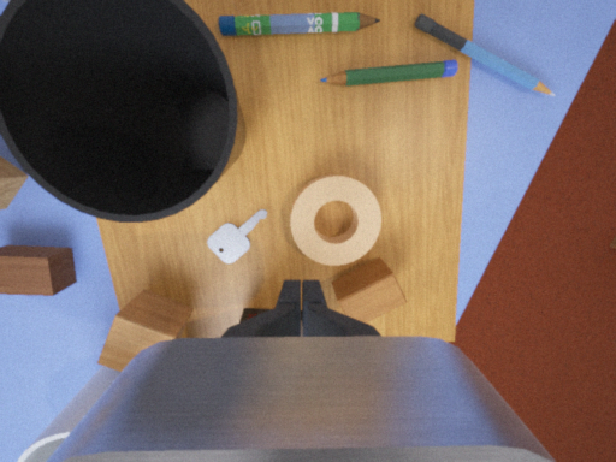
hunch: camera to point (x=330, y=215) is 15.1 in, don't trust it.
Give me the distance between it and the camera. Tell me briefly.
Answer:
9 in.
